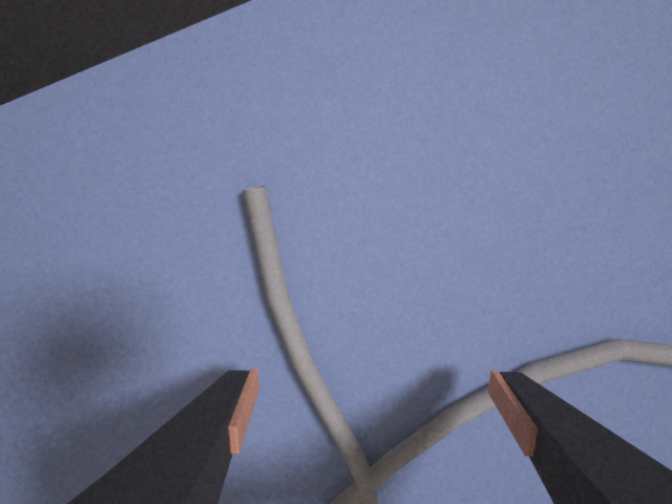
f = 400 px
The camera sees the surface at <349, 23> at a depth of 11 centimeters.
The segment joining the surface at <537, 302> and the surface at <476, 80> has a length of 7 centimeters.
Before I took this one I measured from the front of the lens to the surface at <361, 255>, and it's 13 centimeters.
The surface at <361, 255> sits 13 centimeters from the camera.
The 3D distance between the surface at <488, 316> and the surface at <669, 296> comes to 6 centimeters.
